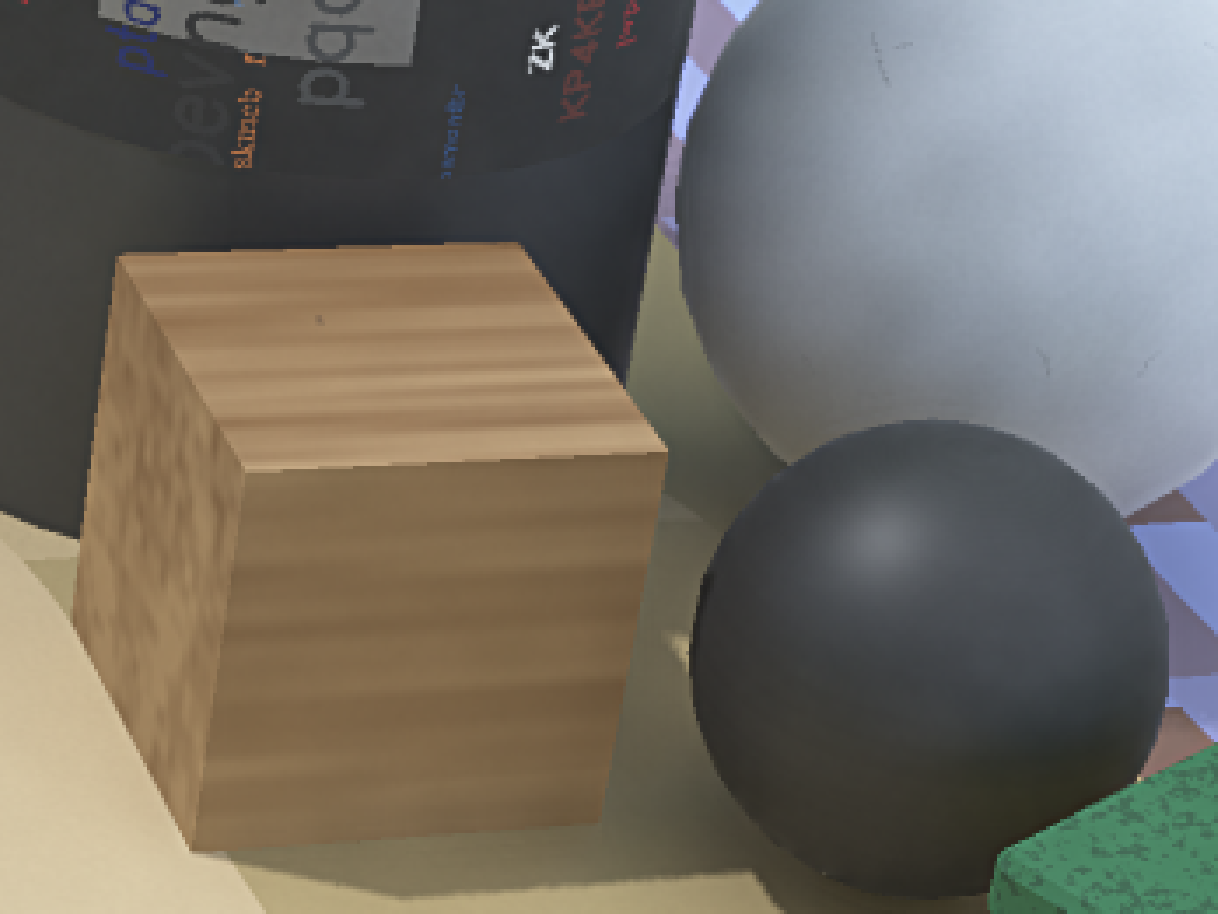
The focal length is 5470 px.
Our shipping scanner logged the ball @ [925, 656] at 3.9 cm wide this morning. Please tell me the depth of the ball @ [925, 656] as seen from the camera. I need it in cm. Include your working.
Real size: about 3.9 cm (as stated)
Edge pixels: (732, 795), (1113, 509)
Size in pixels = sqrt((1113 - 732)^2 + (795 - 509)^2) = 476 px
Distance from the camera = focal length * real size / size in pixels = 5470 * 3.9 / 476 = 44.8 cm
